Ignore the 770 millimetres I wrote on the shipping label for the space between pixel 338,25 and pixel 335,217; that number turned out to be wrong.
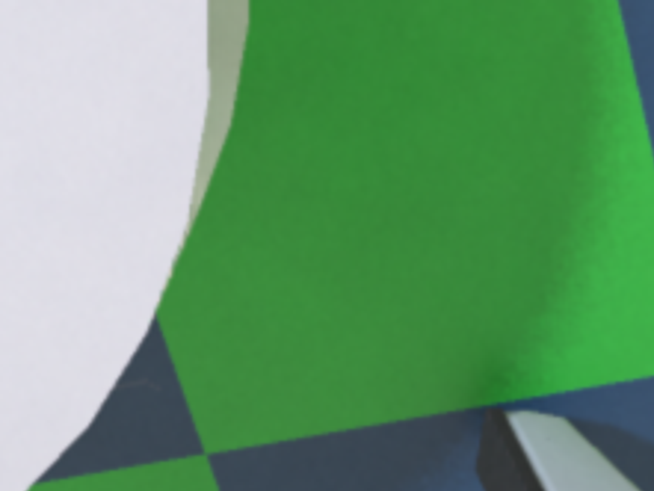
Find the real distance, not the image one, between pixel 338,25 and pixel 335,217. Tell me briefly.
The 3D distance between pixel 338,25 and pixel 335,217 comes to 18 millimetres.
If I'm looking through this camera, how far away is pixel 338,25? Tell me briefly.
The range from the camera to pixel 338,25 is 96 millimetres.
